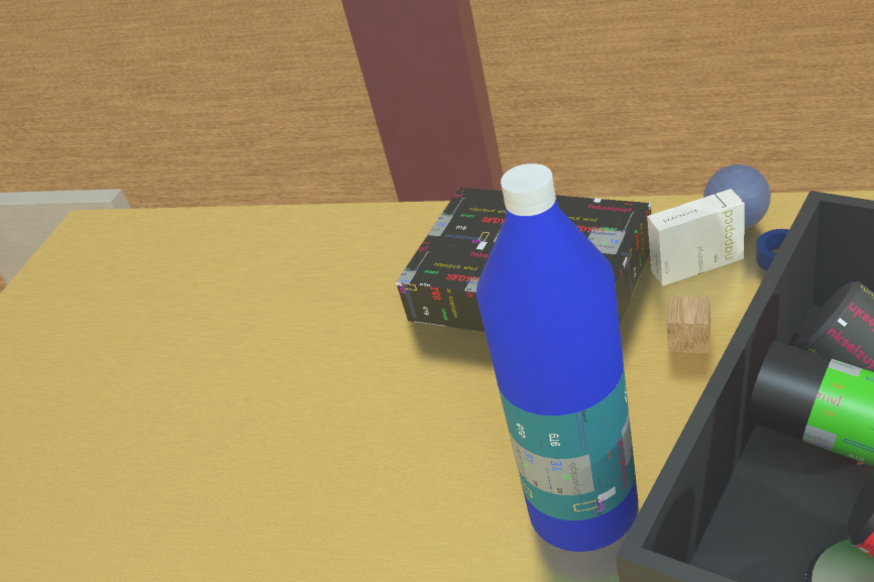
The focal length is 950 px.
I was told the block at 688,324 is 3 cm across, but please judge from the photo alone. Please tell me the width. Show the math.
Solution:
Depth ≈ 84.2 cm
Edge pixels: (666, 324), (709, 324)
Apparent size = 709 − 666 = 43 px
True size = depth × apparent size ÷ focal length = 84.2 × 43 ÷ 950 = 3.8 cm
